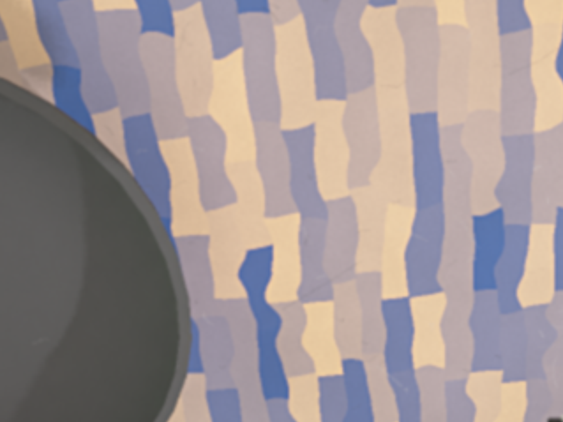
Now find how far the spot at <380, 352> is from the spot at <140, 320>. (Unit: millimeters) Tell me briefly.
Straight line: 73 mm.
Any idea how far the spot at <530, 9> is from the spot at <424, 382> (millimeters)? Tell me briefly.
roughly 112 mm
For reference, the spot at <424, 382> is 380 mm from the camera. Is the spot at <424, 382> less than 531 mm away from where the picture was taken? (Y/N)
Y.
